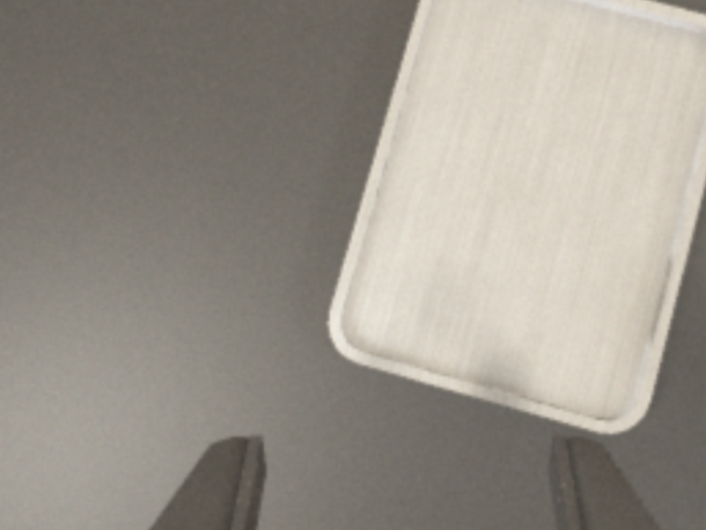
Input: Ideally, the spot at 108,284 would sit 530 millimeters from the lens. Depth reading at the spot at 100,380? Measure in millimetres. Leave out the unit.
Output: 333
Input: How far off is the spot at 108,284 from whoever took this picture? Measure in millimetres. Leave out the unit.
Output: 334
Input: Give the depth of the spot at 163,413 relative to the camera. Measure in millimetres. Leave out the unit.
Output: 330
